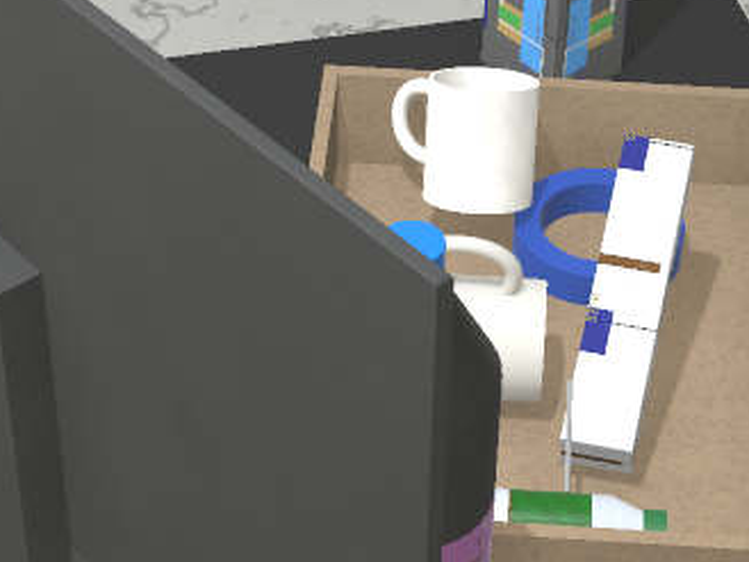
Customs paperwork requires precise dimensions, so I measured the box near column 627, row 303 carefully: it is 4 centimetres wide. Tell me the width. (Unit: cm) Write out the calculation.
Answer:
Actual size ≈ 4.0 cm (from the question)
There's nothing to calculate: the width is 4.0 cm.
